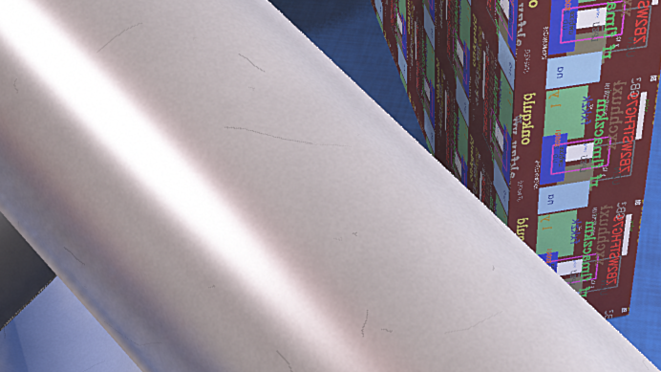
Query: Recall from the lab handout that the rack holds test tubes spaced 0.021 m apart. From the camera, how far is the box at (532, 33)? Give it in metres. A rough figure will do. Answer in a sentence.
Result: Relative to the camera, the box at (532, 33) sits at a depth of 0.48 m.
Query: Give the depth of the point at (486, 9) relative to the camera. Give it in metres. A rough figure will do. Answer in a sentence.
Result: Seen from the camera, the point at (486, 9) lies at a depth of 0.51 m.
